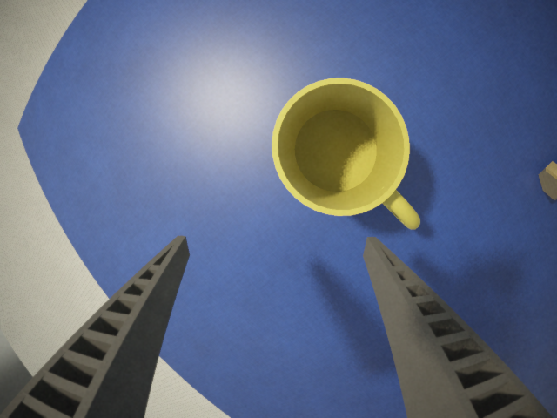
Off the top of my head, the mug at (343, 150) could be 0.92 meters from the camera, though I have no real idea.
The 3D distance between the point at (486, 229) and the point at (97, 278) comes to 0.44 meters.
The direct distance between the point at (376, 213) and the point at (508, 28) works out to 0.24 meters.
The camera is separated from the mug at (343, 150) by 0.2 meters.
